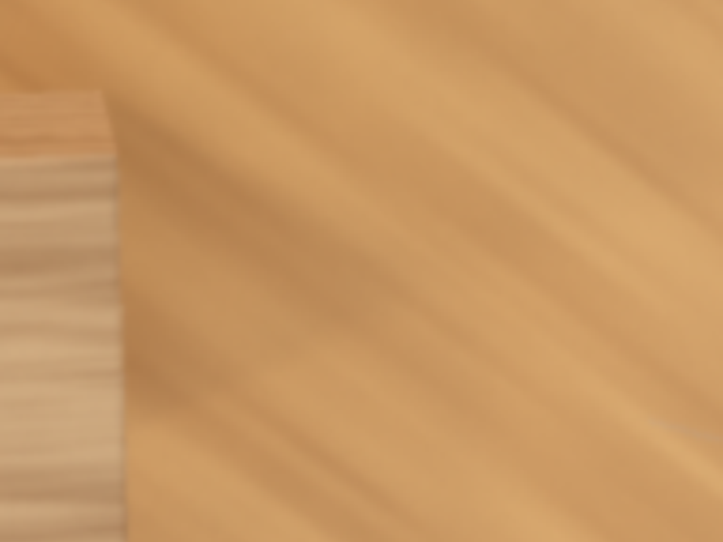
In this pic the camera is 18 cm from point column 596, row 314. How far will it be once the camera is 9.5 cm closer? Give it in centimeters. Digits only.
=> 8.5
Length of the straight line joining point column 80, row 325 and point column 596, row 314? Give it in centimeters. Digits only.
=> 5.6
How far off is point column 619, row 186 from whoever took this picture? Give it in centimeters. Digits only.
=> 17.8
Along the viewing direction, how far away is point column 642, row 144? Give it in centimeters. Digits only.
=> 17.7
